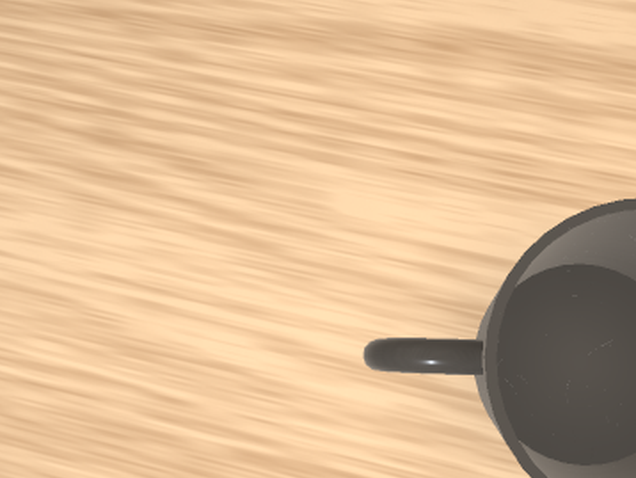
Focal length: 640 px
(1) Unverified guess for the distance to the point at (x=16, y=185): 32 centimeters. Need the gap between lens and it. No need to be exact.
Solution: 30 centimeters
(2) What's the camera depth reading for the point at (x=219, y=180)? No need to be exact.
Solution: 28 centimeters
